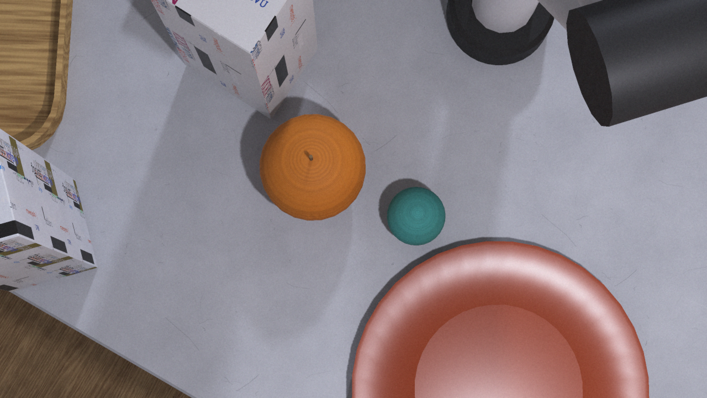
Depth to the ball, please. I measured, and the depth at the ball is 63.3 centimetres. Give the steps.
Depth = 63.3 cm (as stated)
There's nothing to calculate: the depth is 63.3 cm.
